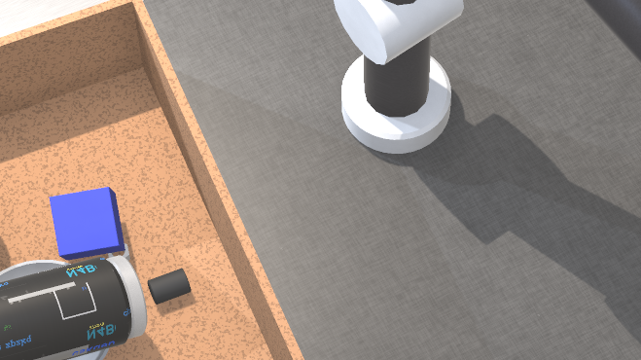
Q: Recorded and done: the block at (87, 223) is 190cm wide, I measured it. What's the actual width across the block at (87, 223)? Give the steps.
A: 190cm can't be right, so I'll go by the picture.
Depth ≈ 211.6 cm
Endpoints: (54, 229), (118, 218)
Span in the image = √((118 - 54)² + (229 - 218)²) = 65 px
Focal length ≈ 2320 px
Real span = depth × span in the image / focal length = 211.6 × 65 / 2320 = 5.9 cm
